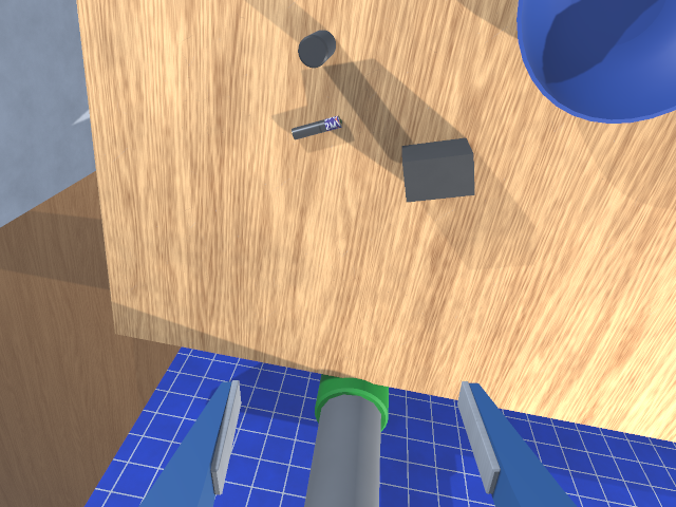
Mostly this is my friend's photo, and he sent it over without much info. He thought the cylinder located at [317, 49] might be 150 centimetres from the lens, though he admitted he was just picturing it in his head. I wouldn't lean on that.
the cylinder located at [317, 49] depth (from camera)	33.6 centimetres
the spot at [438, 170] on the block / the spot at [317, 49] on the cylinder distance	13.2 centimetres
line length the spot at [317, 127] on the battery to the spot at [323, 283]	16.9 centimetres
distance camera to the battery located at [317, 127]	40.7 centimetres
